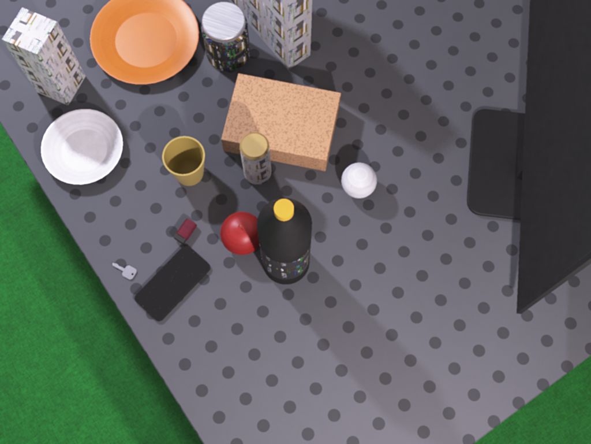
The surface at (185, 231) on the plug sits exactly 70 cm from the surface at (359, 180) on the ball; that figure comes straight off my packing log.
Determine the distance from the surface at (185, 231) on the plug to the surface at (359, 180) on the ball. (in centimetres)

70 cm

